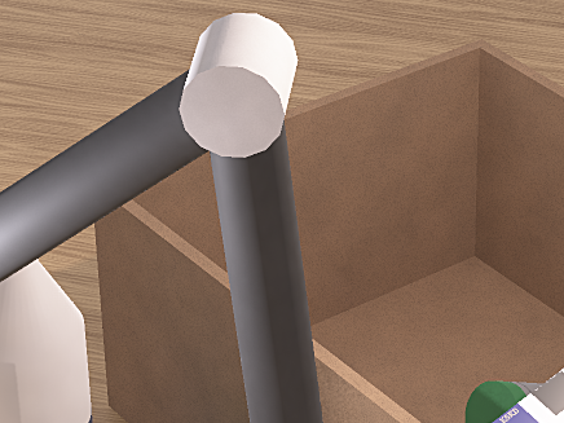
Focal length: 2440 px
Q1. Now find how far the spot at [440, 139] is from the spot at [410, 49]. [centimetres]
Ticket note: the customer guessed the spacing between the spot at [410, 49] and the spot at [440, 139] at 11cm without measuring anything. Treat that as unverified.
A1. ~46cm.

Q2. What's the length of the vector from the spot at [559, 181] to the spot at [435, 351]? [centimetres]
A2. ~18cm.

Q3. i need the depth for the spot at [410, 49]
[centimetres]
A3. ~260cm.

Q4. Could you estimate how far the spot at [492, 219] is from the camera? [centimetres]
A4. ~220cm.

